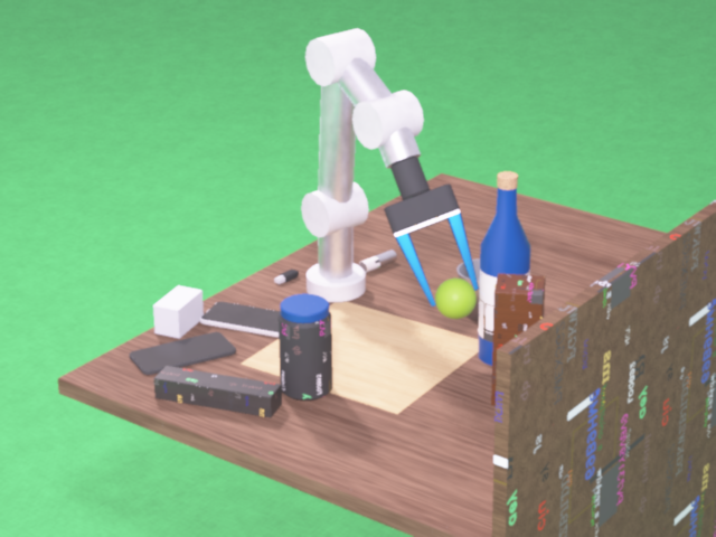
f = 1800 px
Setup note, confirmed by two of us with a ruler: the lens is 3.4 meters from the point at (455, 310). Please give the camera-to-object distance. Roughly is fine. 3.4 meters
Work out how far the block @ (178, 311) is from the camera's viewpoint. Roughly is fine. 3.5 meters
